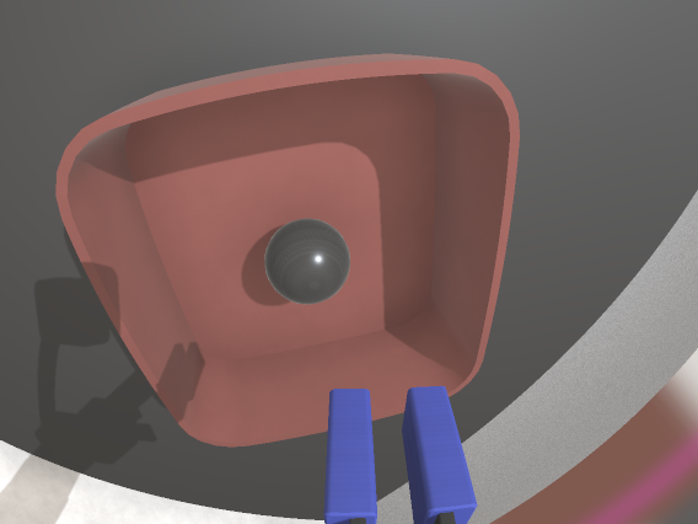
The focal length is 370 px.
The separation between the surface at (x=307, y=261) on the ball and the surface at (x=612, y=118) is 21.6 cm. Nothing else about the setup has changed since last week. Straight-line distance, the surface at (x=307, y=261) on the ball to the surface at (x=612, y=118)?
The answer is 21.6 cm.
